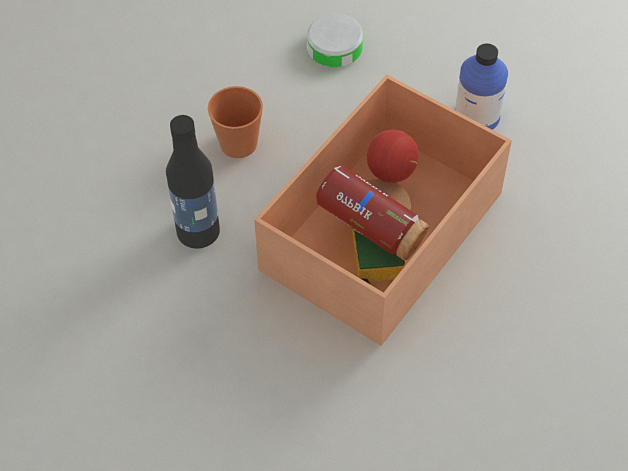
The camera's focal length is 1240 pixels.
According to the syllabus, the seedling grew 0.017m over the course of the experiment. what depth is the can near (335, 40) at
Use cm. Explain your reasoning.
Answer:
Physical span ≈ 8.4 cm
Endpoints: (306, 40), (362, 40)
Span in pixels = 362 - 306 = 56 px
Depth = focal length * physical span / span in pixels = 1240 * 8.4 / 56 = 186.0 cm
